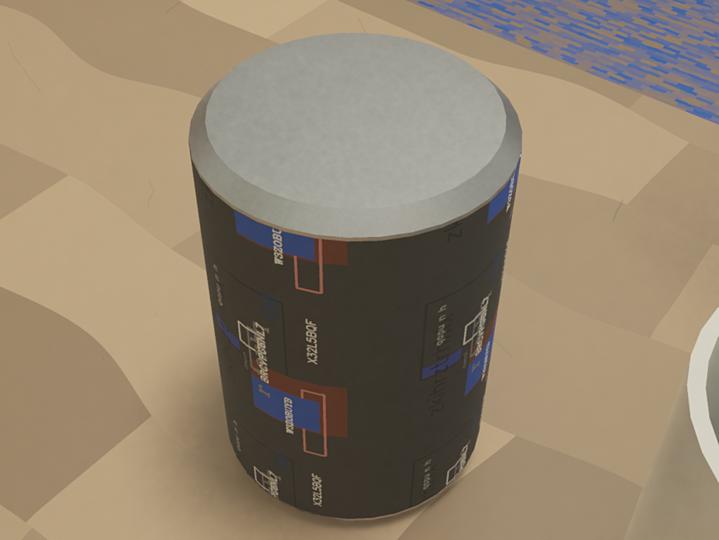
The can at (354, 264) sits 20 cm from the camera.
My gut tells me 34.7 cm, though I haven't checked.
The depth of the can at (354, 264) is 20 cm.
